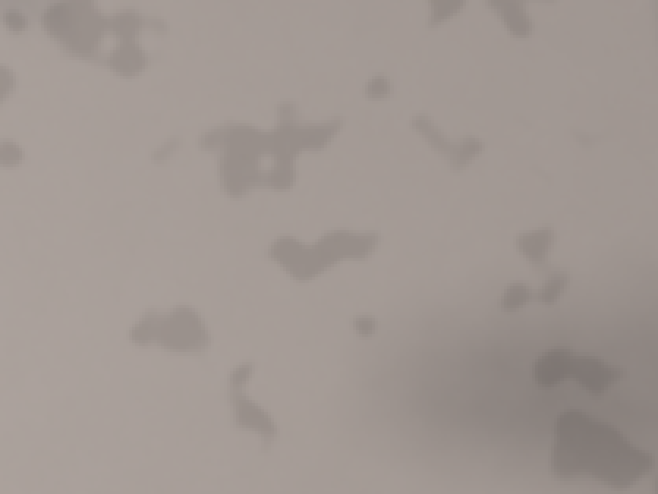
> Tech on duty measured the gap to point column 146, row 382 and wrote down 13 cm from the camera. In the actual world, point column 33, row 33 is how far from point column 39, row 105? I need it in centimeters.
Approx. 0.7 cm.
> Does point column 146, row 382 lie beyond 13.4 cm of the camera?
No.
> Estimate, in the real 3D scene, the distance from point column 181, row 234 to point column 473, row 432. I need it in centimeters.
Approx. 3.7 cm.
